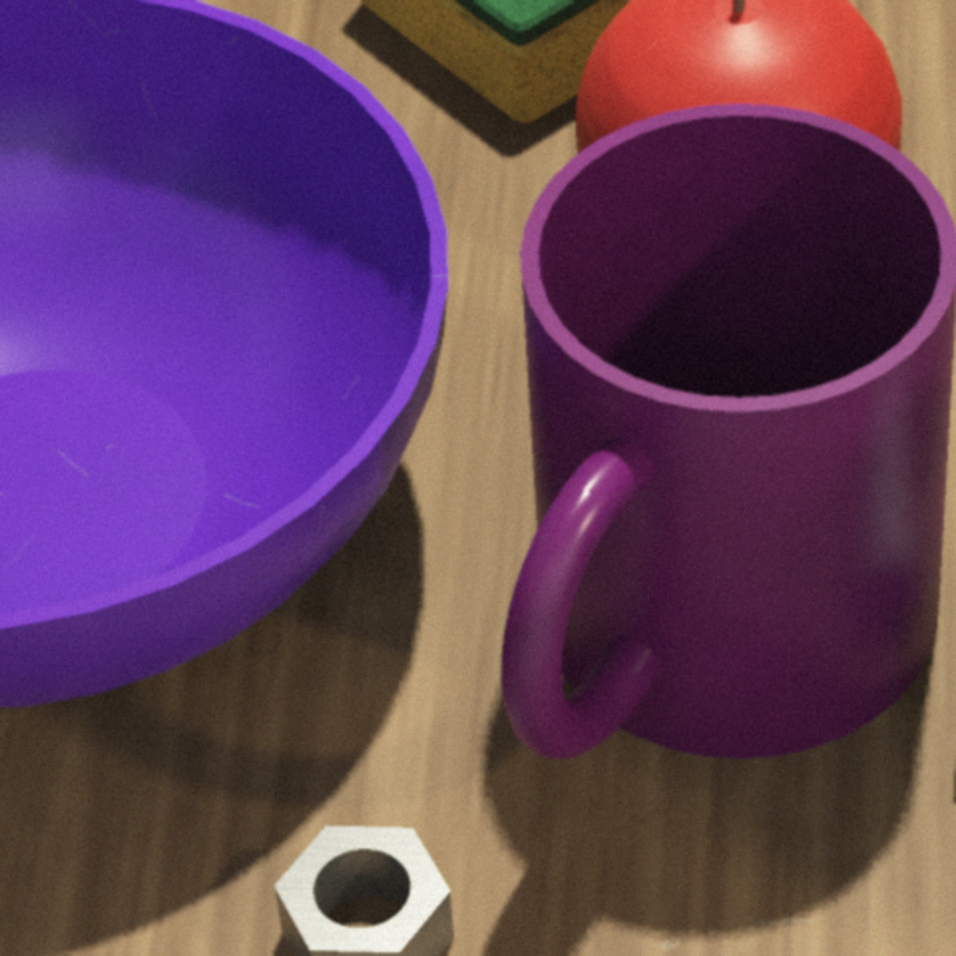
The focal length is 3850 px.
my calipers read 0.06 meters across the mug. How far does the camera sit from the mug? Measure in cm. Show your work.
Real size: about 6.0 cm, as given
Endpoints: (530, 425), (946, 445)
Apparent size = sqrt((946 - 530)^2 + (445 - 425)^2) = 416 px
Distance = focal length * real size / apparent size = 3850 * 6.0 / 416 = 55.5 cm
